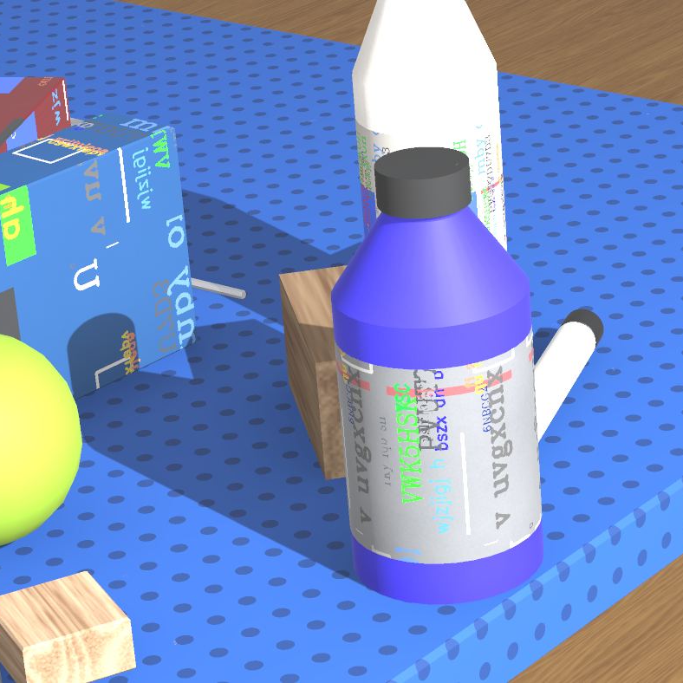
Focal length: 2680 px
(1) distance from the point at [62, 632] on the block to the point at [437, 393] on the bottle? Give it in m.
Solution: about 0.137 m
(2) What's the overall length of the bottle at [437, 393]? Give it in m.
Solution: about 0.148 m
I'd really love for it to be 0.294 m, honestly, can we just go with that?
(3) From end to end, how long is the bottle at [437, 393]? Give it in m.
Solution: about 0.148 m
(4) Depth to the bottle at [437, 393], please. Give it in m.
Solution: about 0.838 m
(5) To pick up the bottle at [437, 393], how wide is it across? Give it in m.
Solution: about 0.063 m
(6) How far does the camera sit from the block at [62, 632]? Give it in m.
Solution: about 0.827 m
